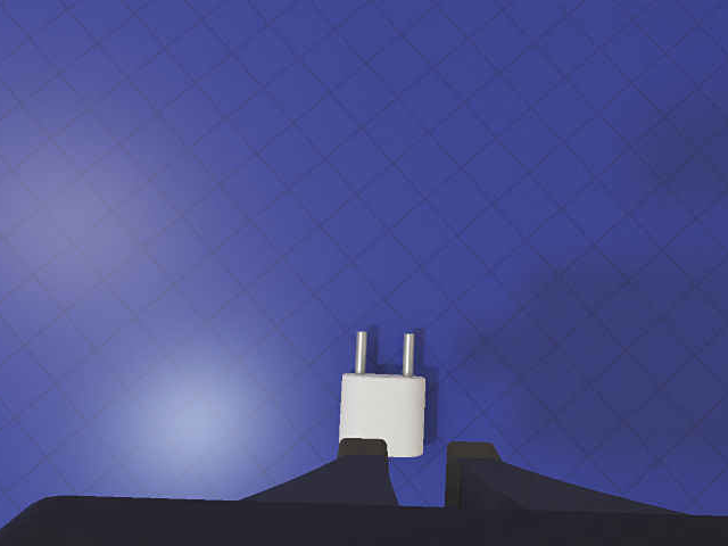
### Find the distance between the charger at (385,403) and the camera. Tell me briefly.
237 mm, roughly.

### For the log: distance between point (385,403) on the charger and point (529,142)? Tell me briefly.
Approximately 130 mm.

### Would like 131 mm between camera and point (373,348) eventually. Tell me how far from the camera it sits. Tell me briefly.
265 mm from the camera.

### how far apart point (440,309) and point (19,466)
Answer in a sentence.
It comes to 184 mm.

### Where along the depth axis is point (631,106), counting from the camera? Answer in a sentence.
Point (631,106) sits about 277 mm away.

